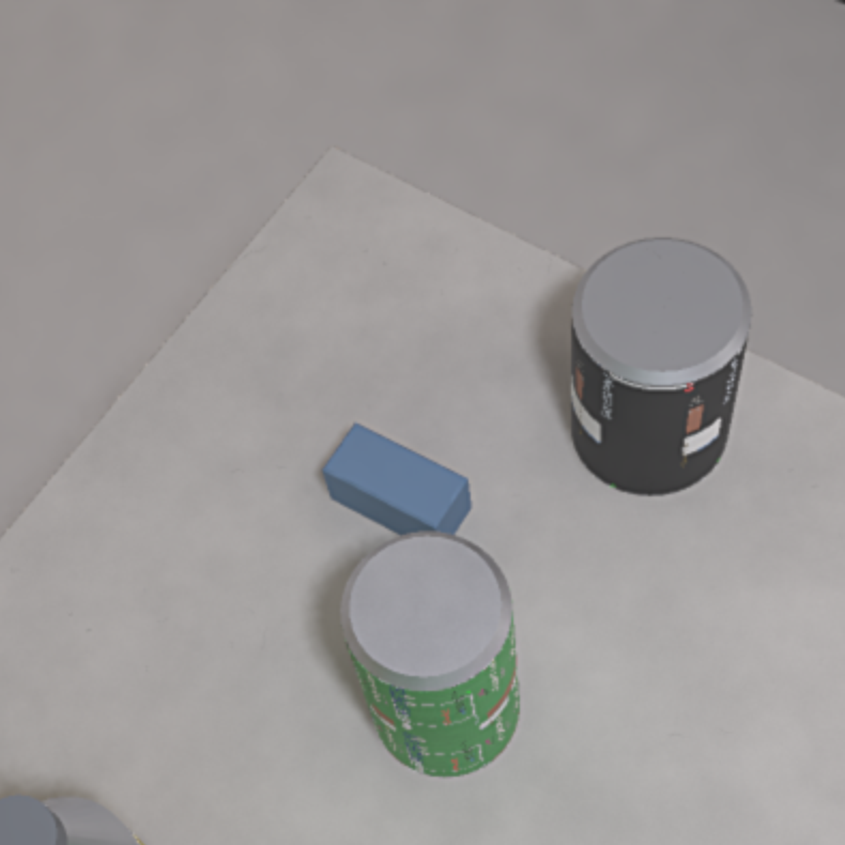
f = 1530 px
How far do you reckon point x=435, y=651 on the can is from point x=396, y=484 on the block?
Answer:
Estimated: 14.8 cm.
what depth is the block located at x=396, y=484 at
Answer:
Around 70.8 cm.
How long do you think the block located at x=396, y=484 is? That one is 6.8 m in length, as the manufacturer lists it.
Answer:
About 6.8 cm, going by the photo. Is 6.8 m a typo?
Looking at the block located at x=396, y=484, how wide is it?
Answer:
The block located at x=396, y=484: about 3.8 cm.
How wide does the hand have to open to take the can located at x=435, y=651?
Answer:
My estimate is 6.1 cm.
